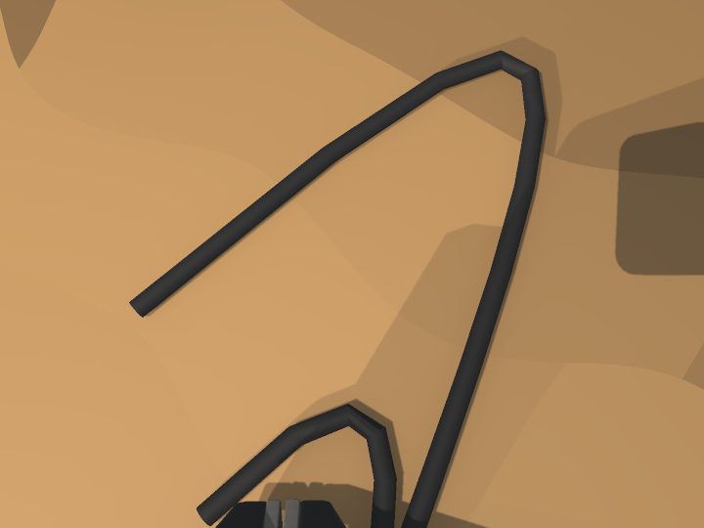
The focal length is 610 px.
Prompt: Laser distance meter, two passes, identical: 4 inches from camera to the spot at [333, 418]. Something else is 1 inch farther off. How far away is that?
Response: 5 inches

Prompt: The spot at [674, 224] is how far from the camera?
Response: 4 inches

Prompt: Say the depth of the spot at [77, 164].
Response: 5 inches

